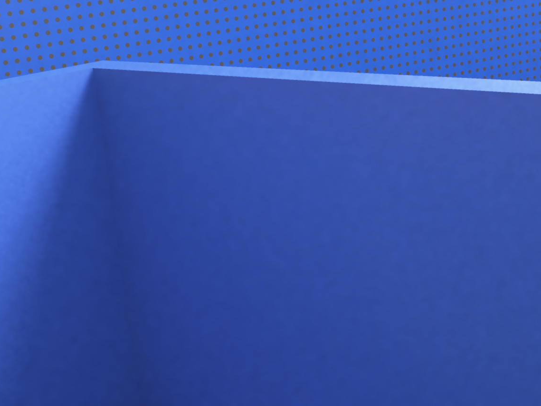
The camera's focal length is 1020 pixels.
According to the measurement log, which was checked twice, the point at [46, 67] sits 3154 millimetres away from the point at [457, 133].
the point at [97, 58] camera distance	3291 millimetres.
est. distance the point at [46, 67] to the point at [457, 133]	3154 millimetres.
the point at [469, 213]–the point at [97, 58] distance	3196 millimetres.
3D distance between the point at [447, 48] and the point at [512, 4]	353 millimetres.
